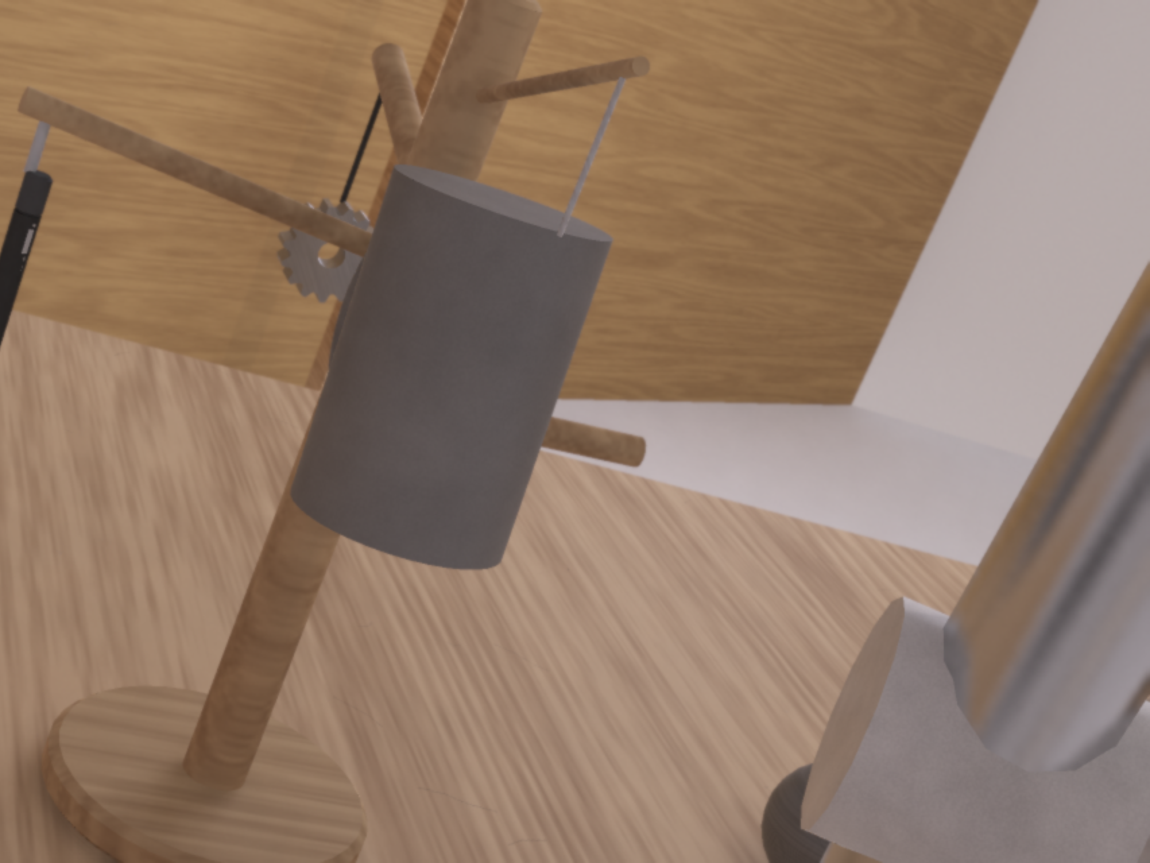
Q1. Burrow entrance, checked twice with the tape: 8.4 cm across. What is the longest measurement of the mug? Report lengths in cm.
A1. 10.8 cm

